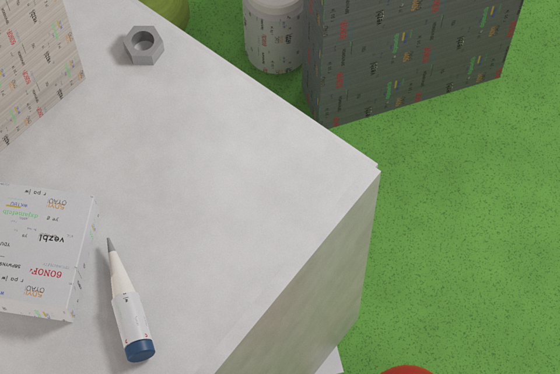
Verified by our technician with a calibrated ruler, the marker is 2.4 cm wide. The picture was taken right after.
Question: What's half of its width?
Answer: 1.2 cm

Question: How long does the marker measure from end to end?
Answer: 11.5 cm

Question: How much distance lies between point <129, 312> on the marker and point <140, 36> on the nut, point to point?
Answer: 28.1 cm

